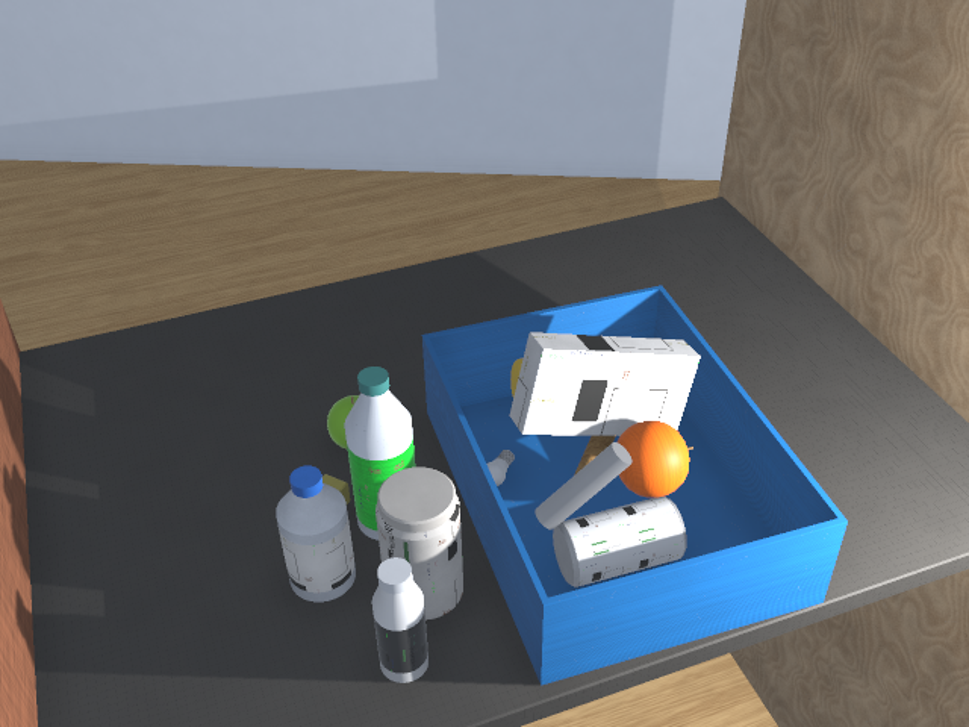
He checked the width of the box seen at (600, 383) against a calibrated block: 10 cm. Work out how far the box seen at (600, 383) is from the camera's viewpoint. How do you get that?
Real size ≈ 10.0 cm (as stated)
Endpoints: (603, 434), (607, 336)
Size in pixels = √((607 − 603)² + (434 − 336)²) = 98 px
Focal length ≈ 1050 px
Depth = focal length × real size / size in pixels = 1050 × 10.0 / 98 = 107.1 cm
